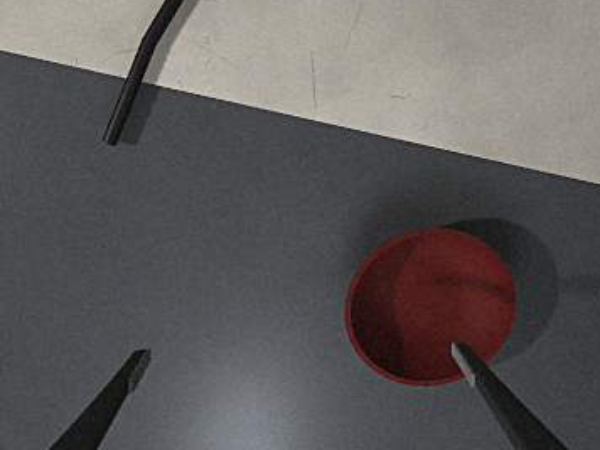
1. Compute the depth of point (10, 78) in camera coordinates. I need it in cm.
22
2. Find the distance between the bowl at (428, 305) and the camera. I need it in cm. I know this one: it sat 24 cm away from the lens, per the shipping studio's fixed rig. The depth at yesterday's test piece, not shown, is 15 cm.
24
